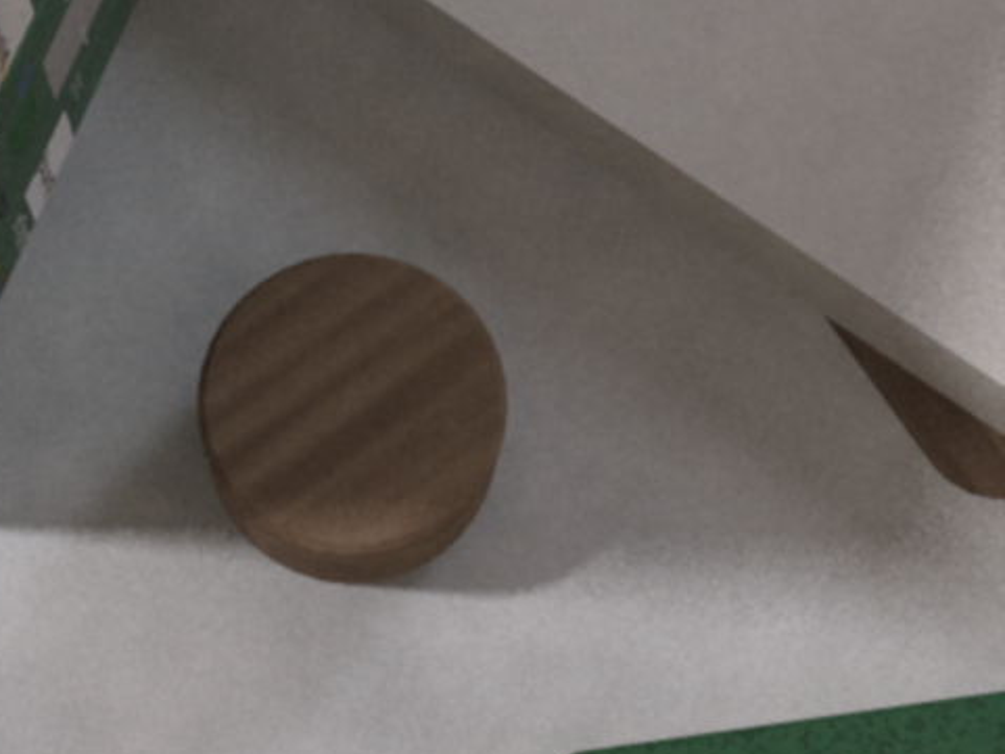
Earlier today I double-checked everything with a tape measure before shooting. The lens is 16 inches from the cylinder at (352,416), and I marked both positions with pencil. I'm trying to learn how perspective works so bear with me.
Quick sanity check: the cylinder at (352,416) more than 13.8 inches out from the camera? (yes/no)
yes
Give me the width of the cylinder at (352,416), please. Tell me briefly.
2 inches wide.
